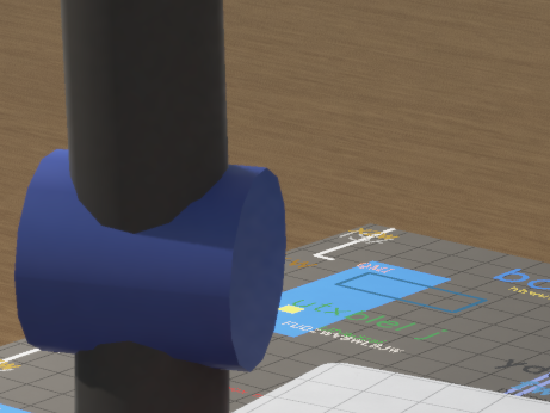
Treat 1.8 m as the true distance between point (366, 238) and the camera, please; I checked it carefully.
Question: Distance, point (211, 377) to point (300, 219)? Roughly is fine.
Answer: 3.9 m

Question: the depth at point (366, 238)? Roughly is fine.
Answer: 1.8 m

